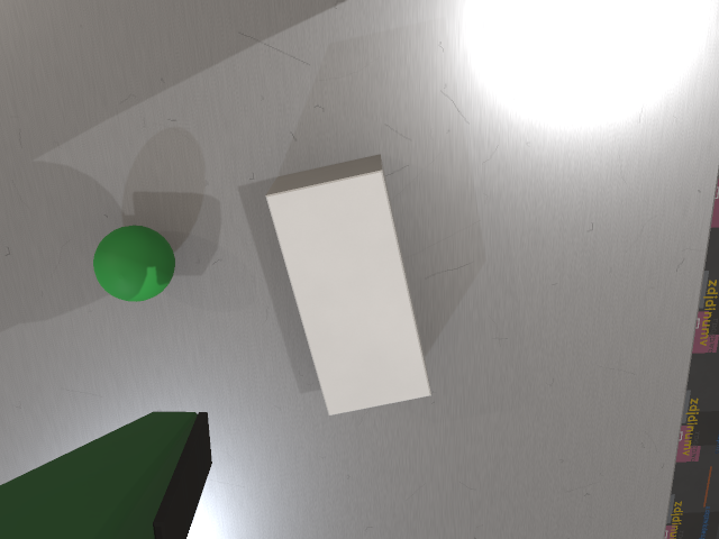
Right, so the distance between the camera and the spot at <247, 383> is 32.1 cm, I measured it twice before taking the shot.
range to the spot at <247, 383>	32.1 cm
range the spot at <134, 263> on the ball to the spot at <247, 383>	8.9 cm
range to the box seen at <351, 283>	26.3 cm
